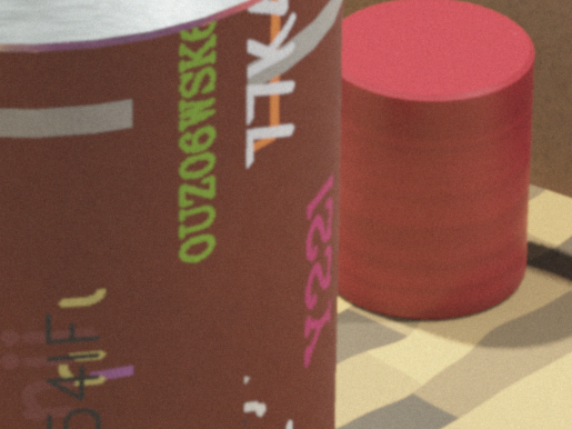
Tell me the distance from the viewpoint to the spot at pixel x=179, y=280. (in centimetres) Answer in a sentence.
The depth is 60.3 cm.
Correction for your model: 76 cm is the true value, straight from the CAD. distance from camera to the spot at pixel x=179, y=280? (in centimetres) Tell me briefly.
76 cm, as you mentioned.
